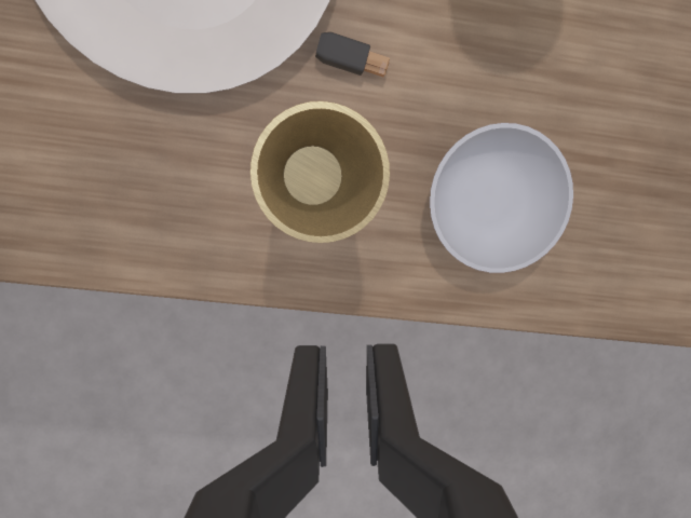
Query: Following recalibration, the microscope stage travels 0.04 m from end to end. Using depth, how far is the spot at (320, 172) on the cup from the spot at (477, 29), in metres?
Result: 0.15
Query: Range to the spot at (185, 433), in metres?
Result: 1.1
